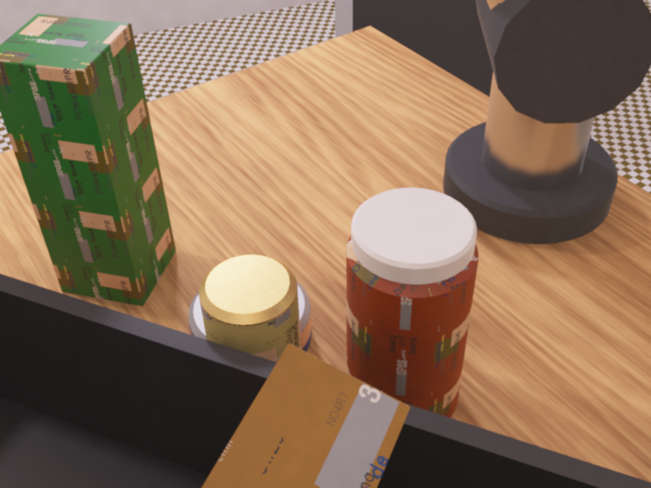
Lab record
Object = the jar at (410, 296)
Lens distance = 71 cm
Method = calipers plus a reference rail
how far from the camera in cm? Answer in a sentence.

That's 71 cm.

